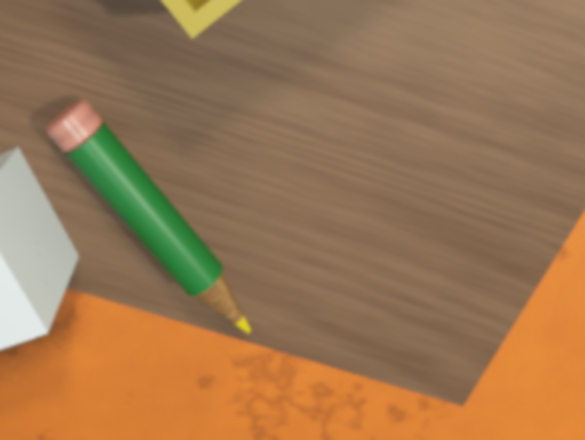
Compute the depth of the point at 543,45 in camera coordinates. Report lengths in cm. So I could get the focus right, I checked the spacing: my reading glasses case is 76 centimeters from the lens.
21.2cm

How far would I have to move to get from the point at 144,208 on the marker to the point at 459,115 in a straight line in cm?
10.2cm

